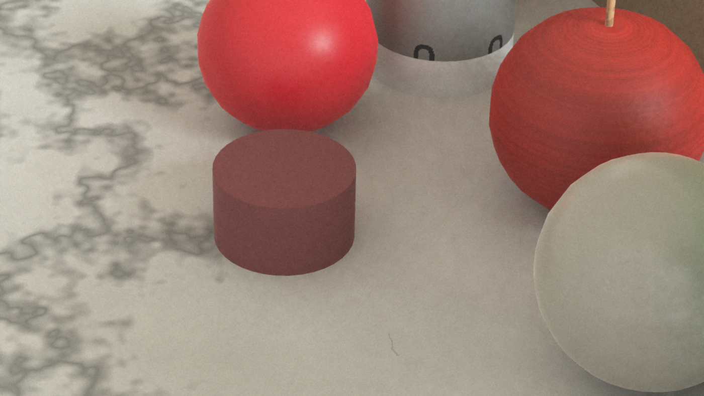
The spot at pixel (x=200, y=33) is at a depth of 655 mm.
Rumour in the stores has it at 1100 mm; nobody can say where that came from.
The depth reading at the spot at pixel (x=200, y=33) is 655 mm.
